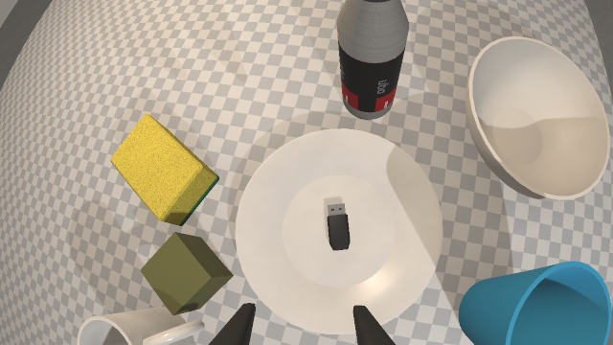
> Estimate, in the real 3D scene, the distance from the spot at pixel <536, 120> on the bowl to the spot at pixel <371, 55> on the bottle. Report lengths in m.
0.201 m
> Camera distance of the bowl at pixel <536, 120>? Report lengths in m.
0.252 m
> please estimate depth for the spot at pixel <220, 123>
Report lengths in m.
0.3 m
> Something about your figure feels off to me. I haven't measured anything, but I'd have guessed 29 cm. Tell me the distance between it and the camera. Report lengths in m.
0.3 m
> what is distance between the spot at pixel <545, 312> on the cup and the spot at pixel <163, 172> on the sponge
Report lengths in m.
0.33 m
